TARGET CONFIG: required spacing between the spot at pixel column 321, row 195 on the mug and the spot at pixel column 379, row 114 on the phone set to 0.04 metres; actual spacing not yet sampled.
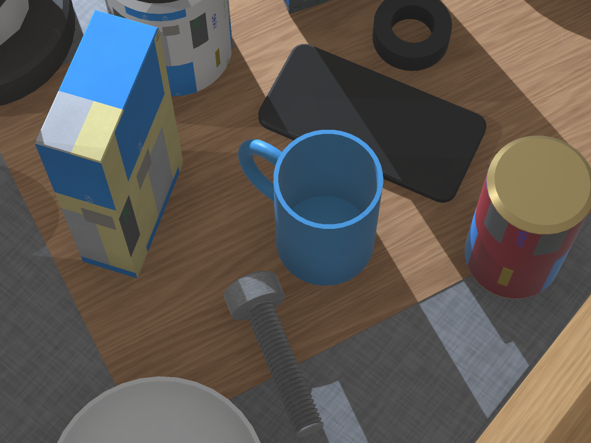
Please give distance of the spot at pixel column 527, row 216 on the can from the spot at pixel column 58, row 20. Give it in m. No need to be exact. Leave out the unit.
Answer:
0.37
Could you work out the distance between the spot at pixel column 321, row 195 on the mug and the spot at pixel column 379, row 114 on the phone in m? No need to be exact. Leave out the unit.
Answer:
0.07
